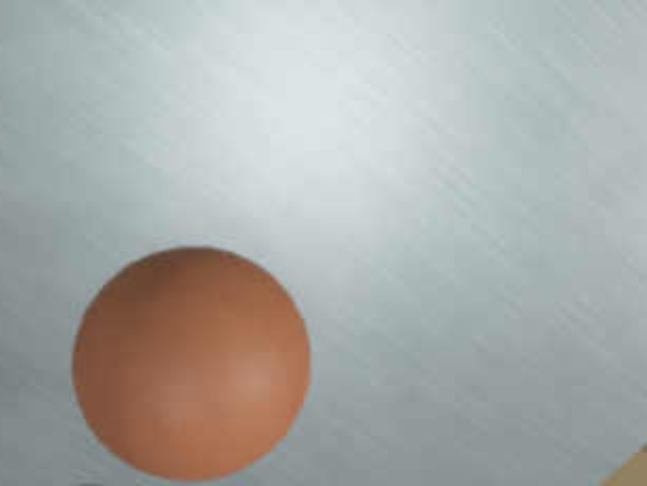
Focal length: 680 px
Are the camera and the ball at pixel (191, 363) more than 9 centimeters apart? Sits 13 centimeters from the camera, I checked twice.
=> yep
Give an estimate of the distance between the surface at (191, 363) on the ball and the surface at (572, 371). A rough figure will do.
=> 11 centimeters
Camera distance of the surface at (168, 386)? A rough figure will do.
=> 13 centimeters
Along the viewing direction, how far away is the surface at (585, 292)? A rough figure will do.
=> 18 centimeters
